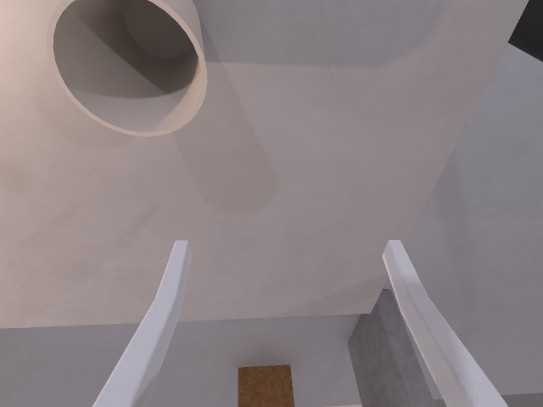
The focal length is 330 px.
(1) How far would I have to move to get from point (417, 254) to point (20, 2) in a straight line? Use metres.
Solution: 2.158
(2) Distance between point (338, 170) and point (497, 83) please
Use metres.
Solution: 1.318
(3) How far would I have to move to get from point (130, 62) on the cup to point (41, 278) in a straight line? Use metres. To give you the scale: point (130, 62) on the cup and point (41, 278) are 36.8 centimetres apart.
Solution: 0.368
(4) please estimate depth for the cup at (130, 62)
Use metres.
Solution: 0.243
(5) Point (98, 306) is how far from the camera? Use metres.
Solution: 0.516
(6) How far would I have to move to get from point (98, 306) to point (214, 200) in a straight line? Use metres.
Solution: 0.294
